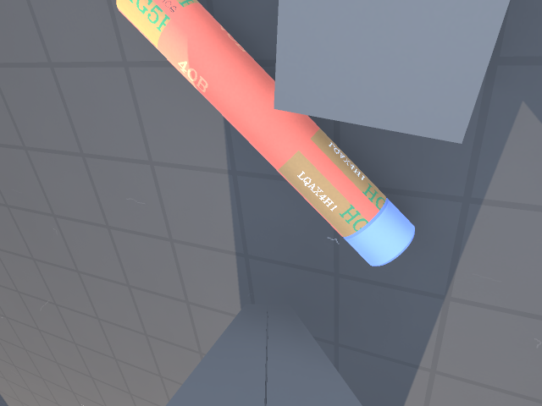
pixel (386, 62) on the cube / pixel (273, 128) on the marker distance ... 0.04 m
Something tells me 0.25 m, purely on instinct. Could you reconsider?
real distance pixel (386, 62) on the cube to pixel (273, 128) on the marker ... 0.04 m
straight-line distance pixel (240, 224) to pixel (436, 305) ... 0.08 m
